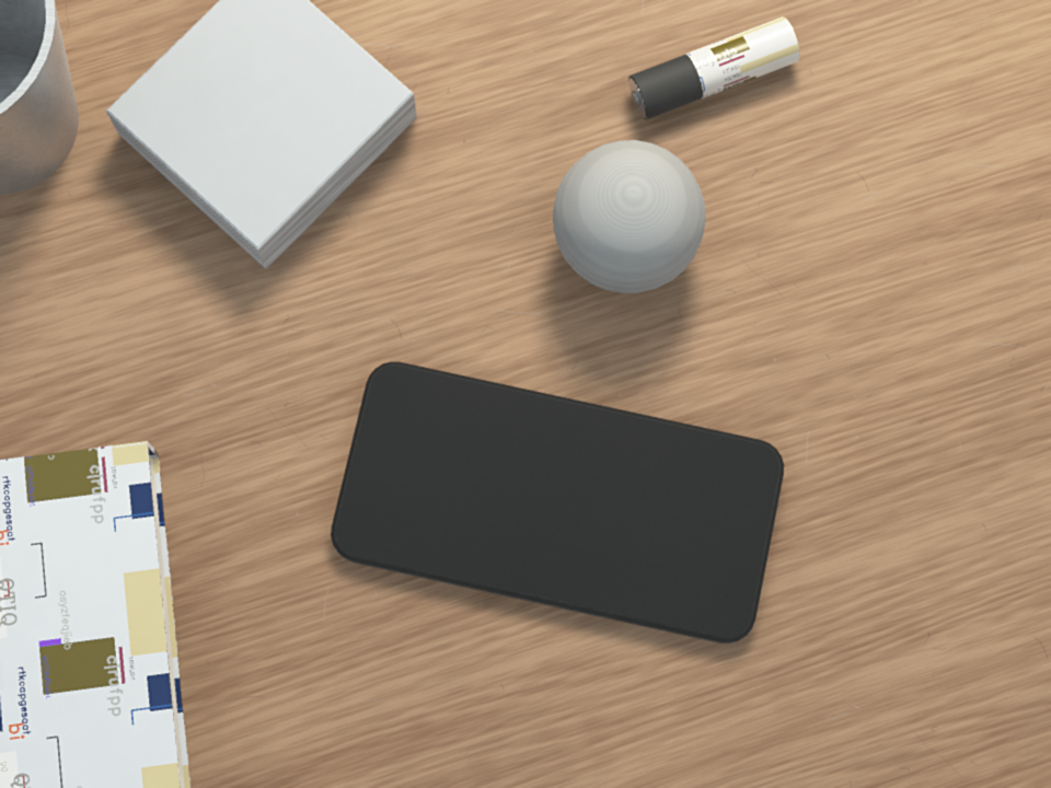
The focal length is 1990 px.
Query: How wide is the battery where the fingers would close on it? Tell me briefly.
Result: The battery: about 18 millimetres.
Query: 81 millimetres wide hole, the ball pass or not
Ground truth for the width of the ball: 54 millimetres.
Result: Yes
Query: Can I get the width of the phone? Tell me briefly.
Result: 76 millimetres
